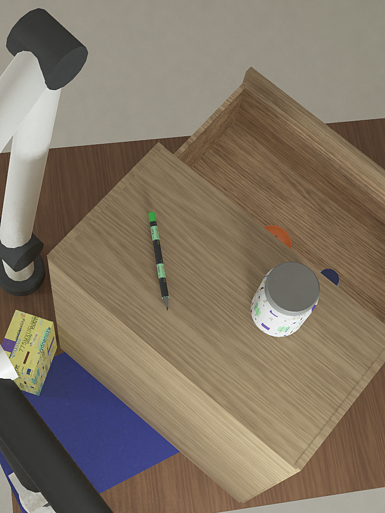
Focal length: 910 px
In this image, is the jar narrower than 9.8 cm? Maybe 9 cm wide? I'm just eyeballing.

yep

